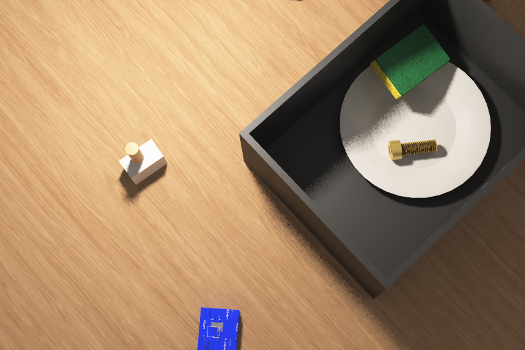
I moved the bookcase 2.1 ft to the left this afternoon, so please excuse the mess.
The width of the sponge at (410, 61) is 0.2 ft.
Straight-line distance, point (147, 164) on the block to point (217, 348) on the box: 1 ft.
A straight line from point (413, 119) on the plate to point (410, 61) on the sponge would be 0.3 ft long.
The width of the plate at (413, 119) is 0.8 ft.
